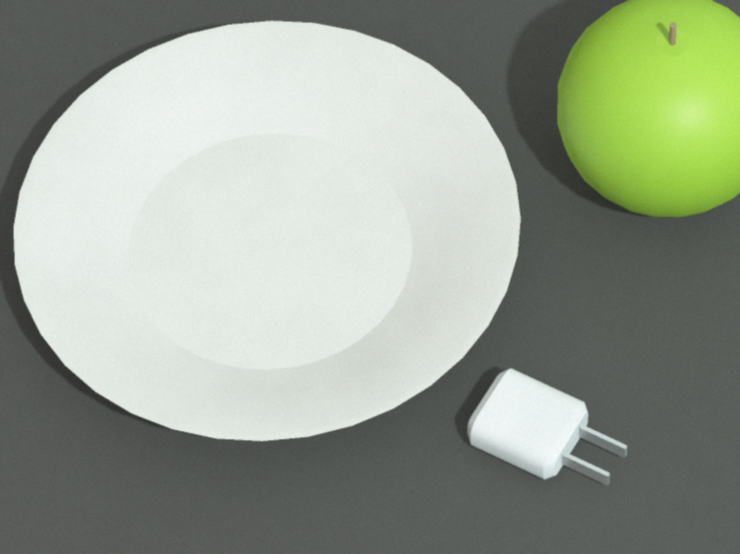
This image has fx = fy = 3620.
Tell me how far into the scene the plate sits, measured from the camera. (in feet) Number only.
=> 4.4
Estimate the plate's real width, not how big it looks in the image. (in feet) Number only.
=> 0.6
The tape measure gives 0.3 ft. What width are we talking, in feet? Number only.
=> 0.3
